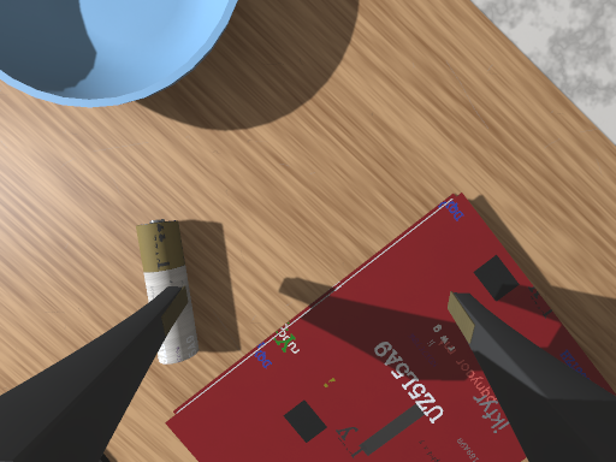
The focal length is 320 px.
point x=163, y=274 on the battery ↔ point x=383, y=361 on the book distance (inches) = 4.3
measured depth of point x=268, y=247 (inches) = 6.3
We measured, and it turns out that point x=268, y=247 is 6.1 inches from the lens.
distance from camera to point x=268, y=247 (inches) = 6.1
